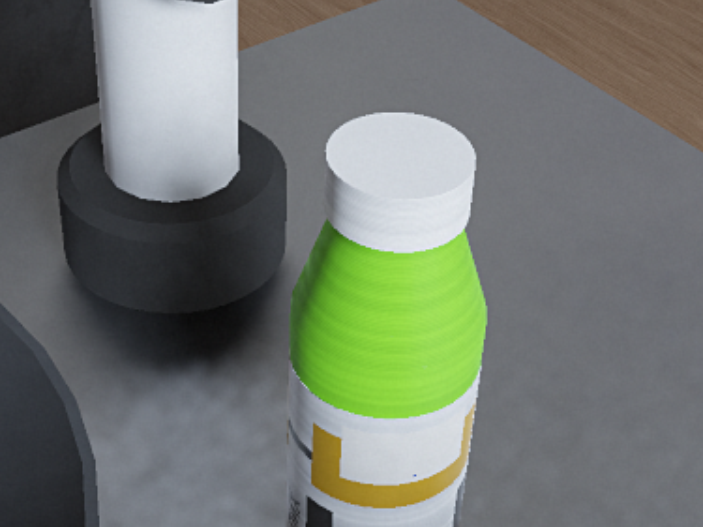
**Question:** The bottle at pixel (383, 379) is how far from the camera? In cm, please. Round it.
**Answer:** 30 centimetres

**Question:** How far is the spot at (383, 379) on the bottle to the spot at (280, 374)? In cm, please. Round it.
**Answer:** 13 centimetres

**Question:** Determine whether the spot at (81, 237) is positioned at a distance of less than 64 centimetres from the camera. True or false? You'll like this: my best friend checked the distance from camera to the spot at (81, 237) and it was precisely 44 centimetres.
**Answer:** true

